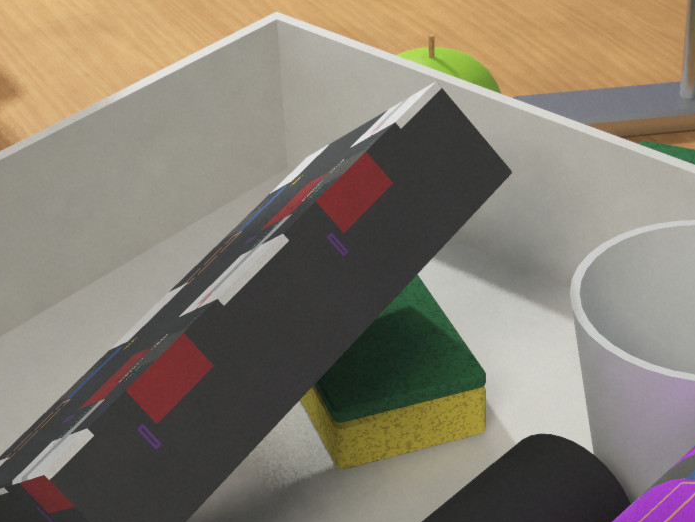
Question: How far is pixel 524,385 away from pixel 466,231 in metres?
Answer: 0.098 metres

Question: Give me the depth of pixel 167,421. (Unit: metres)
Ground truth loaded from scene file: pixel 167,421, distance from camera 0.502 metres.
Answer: 0.502 metres

